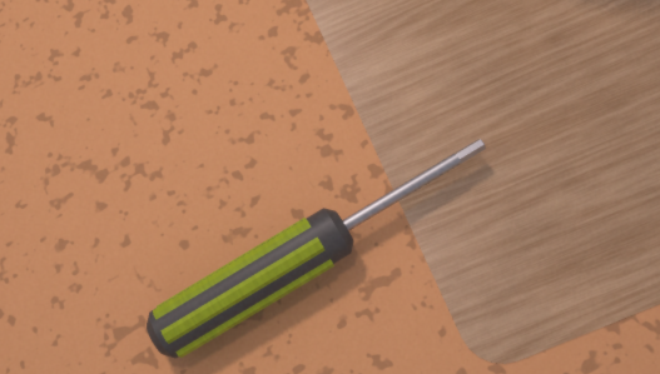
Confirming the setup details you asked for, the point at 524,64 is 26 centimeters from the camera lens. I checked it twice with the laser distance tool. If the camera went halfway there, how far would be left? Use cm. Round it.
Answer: 13 centimeters
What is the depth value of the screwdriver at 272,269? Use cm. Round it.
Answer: 23 centimeters
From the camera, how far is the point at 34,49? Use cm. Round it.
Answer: 29 centimeters
